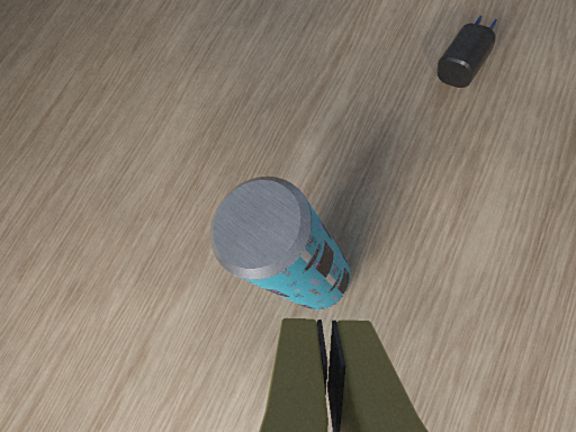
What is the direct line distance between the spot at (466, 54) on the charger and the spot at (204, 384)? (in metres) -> Roughly 0.338 m.
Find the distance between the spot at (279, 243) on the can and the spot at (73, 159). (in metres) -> Somewhere around 0.383 m.
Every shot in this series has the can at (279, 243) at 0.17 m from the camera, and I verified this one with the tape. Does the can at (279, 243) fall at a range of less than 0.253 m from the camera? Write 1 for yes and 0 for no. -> 1
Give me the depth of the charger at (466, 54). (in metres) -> That's 0.297 m.
